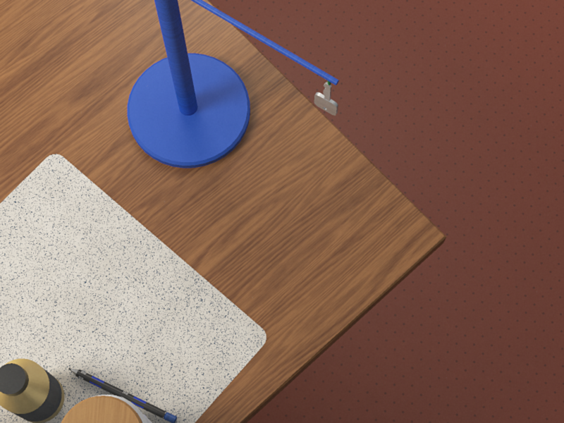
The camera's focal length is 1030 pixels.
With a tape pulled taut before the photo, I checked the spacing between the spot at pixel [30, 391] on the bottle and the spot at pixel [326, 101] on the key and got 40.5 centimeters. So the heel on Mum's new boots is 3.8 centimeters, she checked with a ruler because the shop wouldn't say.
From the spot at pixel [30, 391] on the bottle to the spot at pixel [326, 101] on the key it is 40.5 centimeters.
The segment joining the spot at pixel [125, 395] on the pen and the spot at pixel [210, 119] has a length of 33.1 centimeters.
